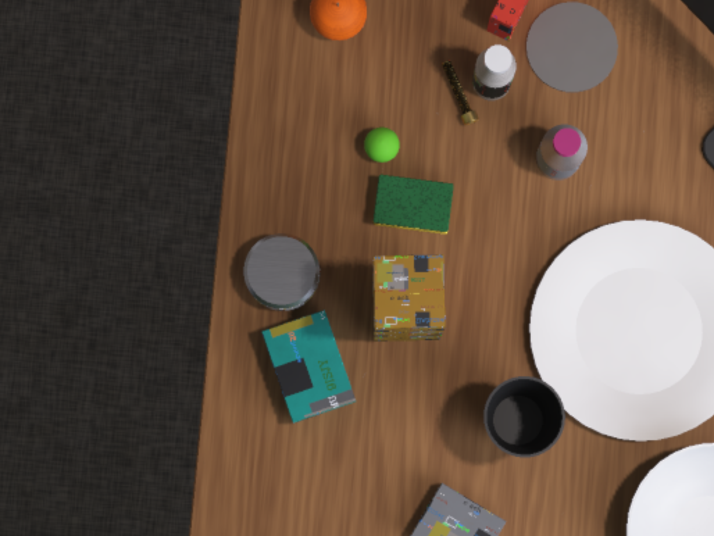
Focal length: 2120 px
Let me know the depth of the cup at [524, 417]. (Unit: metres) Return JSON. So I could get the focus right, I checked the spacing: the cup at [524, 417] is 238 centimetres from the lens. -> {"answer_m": 2.38}
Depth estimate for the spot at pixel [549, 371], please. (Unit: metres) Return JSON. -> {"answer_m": 2.37}
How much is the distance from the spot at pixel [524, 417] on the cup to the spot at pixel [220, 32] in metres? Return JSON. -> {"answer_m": 1.22}
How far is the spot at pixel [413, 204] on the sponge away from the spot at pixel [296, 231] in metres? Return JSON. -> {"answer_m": 0.14}
